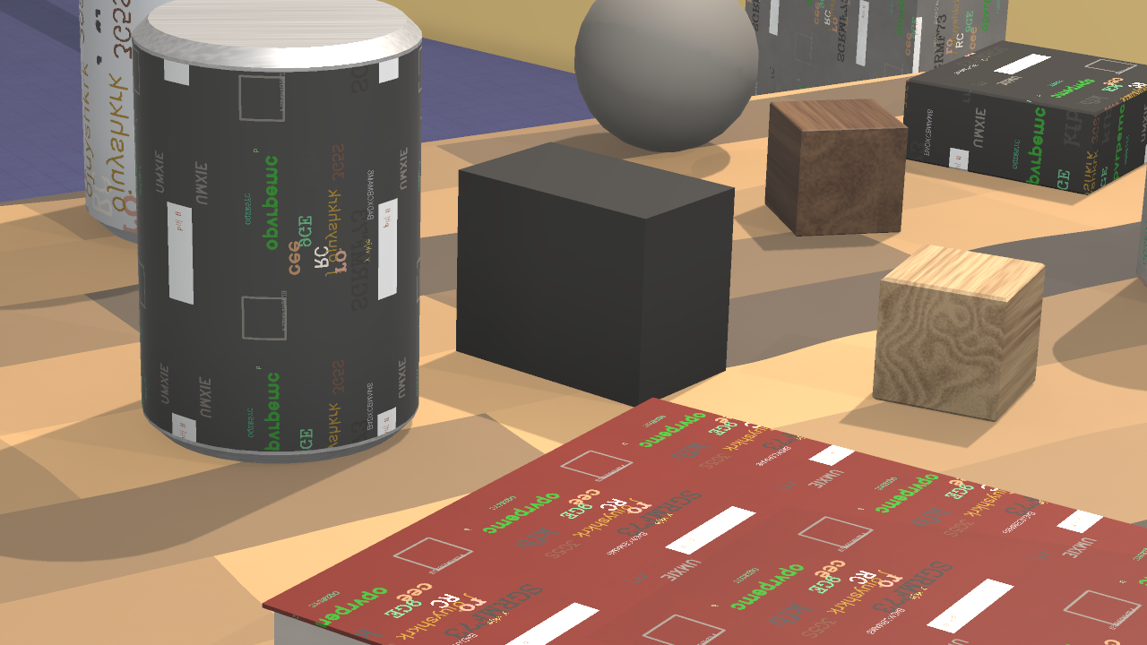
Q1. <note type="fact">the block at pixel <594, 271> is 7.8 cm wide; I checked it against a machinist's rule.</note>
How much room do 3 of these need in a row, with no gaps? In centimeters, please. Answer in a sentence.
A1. That comes to 23.4cm.

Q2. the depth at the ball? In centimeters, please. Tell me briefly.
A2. Depth: 95.1cm.

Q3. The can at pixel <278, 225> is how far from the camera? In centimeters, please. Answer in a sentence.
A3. The depth is 67.7cm.

